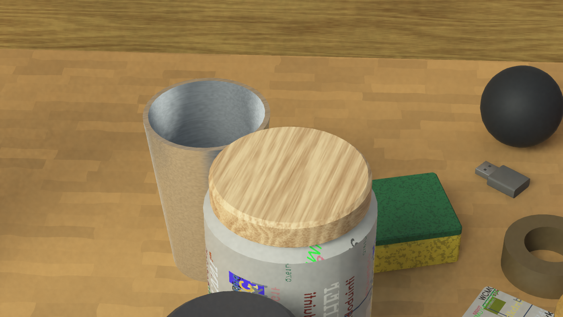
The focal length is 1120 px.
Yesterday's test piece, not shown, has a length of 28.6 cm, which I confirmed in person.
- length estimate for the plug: 3.5 cm.
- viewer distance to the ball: 74.9 cm.
